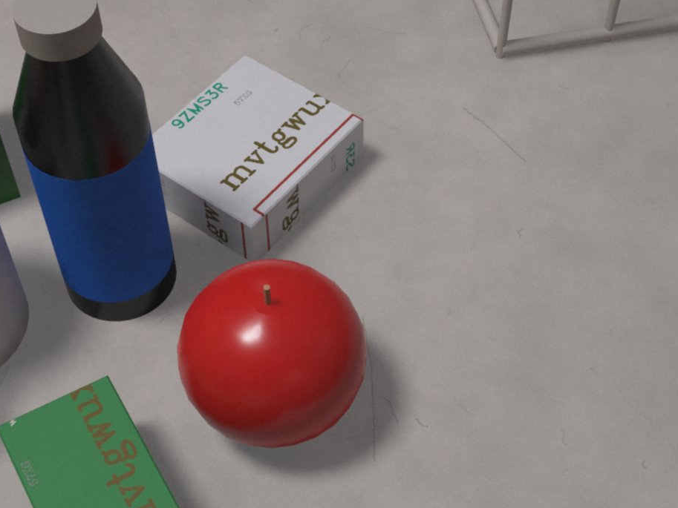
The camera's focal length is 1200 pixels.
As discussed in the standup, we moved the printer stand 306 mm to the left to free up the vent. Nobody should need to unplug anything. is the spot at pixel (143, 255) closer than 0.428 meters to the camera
no

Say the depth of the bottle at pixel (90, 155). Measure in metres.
0.45 meters

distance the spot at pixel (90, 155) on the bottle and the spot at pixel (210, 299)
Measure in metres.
0.072 meters

